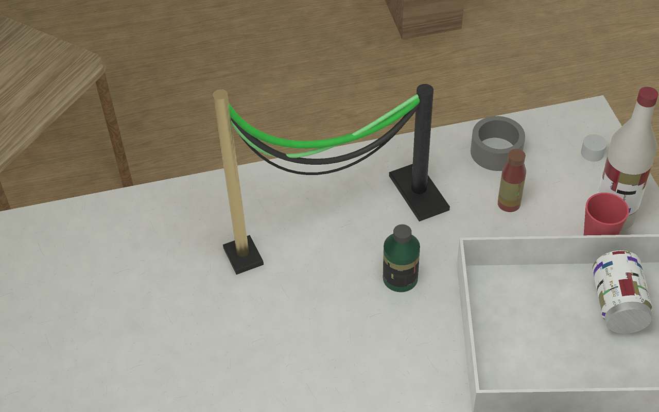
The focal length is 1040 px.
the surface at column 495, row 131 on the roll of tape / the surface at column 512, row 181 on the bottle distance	0.7 ft.
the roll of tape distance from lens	6.6 ft.
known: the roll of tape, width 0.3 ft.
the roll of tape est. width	0.3 ft.
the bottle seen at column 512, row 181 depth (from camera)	5.7 ft.
